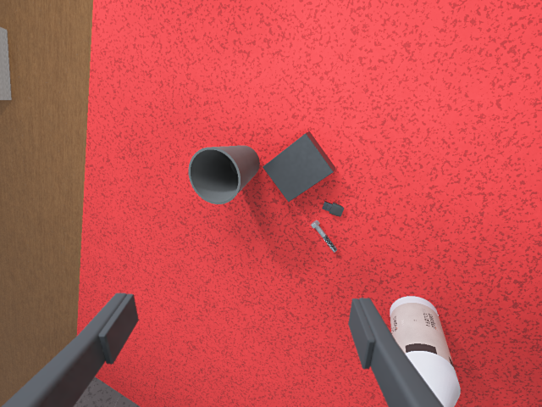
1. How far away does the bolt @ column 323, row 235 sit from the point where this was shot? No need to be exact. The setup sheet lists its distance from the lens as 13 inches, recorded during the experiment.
13 inches
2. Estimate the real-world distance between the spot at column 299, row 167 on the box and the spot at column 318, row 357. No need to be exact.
11 inches
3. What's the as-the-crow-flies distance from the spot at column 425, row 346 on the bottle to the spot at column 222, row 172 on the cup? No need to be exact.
11 inches
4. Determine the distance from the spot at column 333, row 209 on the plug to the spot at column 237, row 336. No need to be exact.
10 inches
